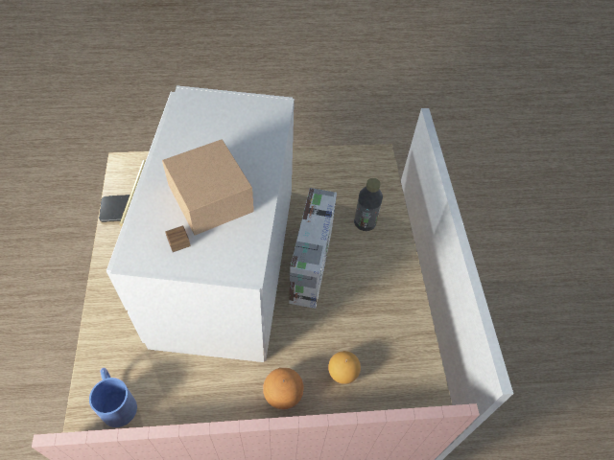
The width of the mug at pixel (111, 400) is 9.1 centimeters.
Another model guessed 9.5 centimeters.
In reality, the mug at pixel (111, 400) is 9.1 centimeters wide.
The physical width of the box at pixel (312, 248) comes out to 6.5 centimeters.
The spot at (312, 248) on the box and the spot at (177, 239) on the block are 30.2 centimeters apart.
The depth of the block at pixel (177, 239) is 88.7 centimeters.
